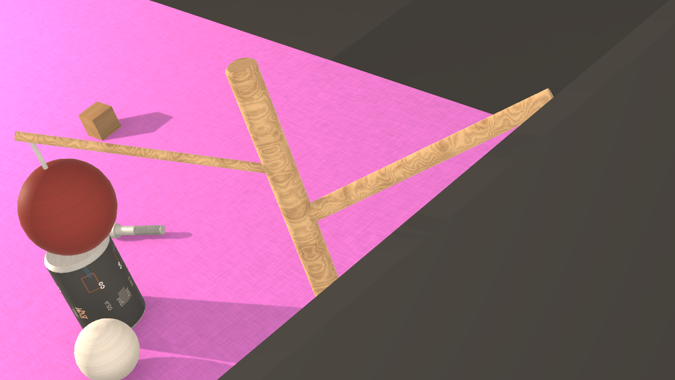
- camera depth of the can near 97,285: 117.2 centimeters
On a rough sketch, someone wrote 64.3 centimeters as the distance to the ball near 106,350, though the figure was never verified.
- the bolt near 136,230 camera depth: 134.8 centimeters
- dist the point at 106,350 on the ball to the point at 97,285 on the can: 8.4 centimeters
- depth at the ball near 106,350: 111.9 centimeters
